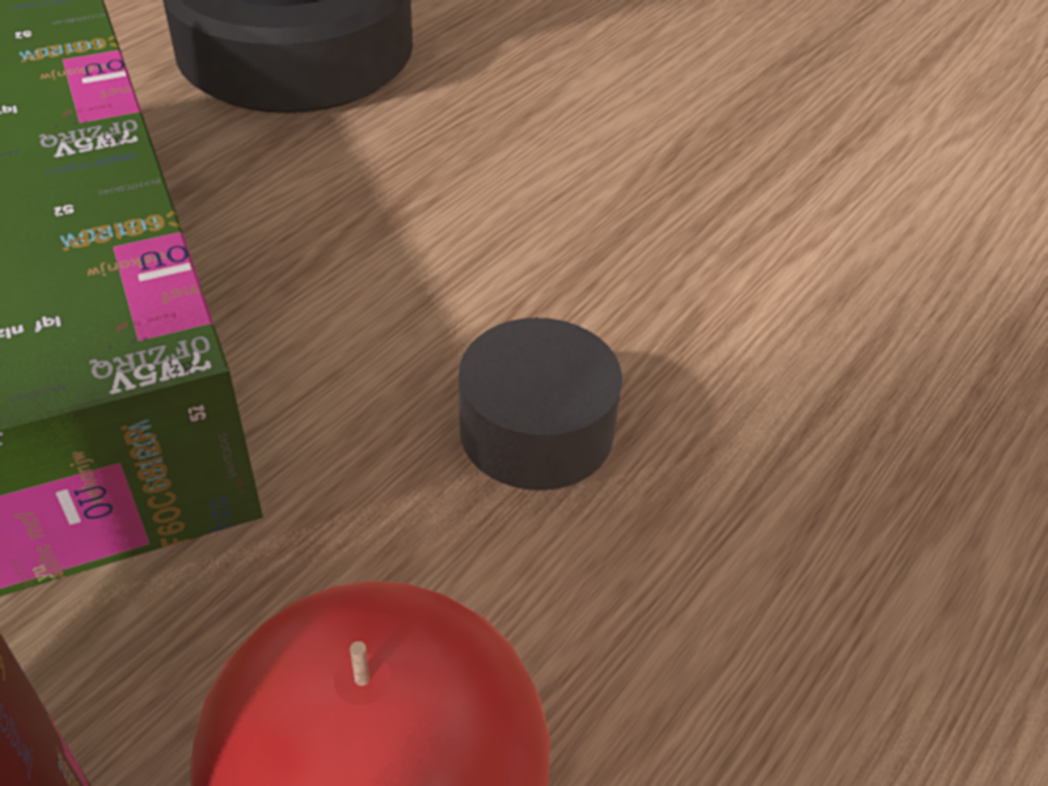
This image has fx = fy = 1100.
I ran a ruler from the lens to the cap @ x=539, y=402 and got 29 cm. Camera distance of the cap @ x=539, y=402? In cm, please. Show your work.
Distance from the camera: about 29.0 cm (as stated)
So the depth is 29.0 cm.
